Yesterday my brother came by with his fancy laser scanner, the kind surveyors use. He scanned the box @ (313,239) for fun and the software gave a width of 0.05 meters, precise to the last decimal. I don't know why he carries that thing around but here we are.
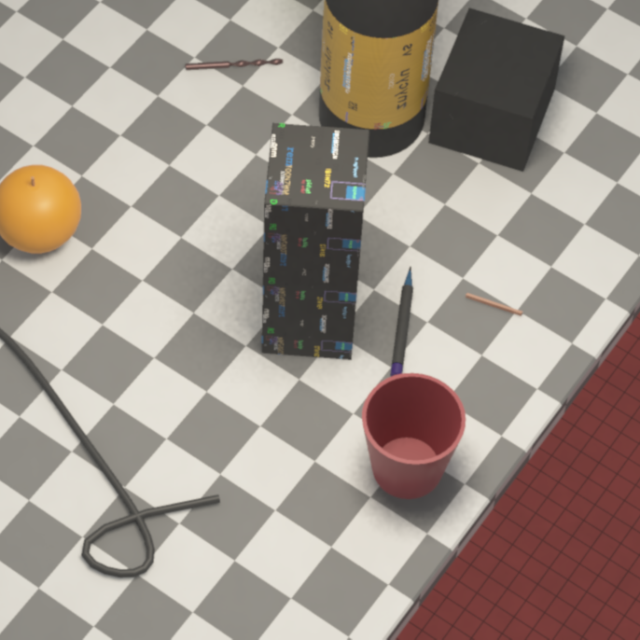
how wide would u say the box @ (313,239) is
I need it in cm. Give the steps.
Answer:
Actual size = 5.0 cm, as given
There's nothing to calculate: the width is 5.0 cm.
